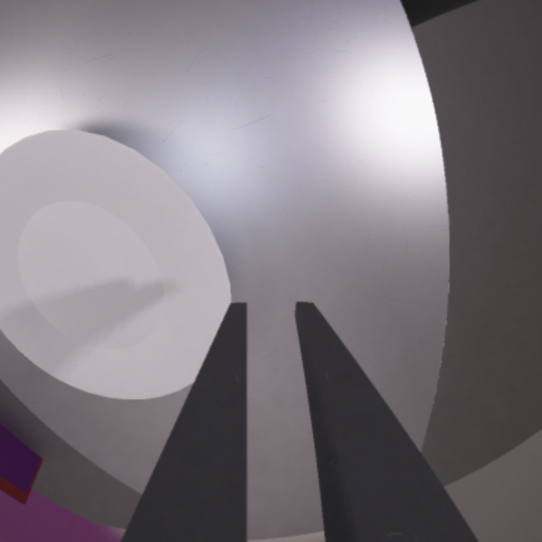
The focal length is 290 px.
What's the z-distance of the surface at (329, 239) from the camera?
20.2 centimetres.
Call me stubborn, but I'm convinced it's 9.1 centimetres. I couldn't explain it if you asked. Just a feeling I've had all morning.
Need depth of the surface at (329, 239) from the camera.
20.2 centimetres.
